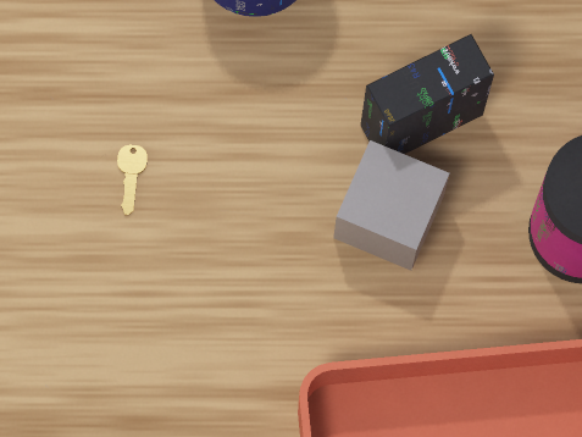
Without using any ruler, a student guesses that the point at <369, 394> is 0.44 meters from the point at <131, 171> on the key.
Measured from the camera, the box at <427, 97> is 1.88 meters away.
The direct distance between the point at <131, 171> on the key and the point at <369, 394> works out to 0.2 meters.
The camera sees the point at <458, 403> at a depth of 1.92 meters.
